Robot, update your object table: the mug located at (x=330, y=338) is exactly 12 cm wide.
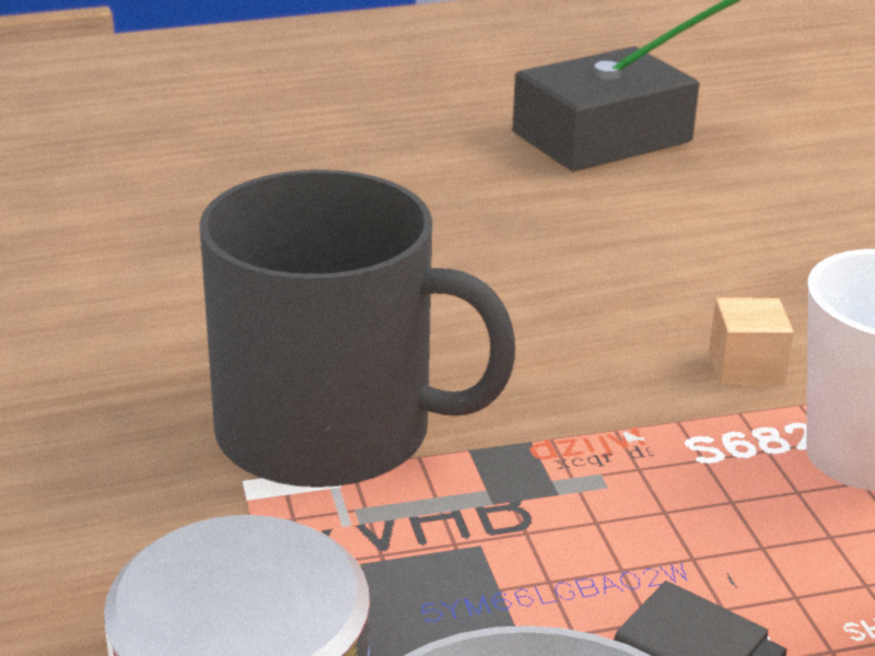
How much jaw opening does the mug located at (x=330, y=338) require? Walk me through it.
True size ≈ 12.0 cm (your figure)
So the width is 12.0 cm.
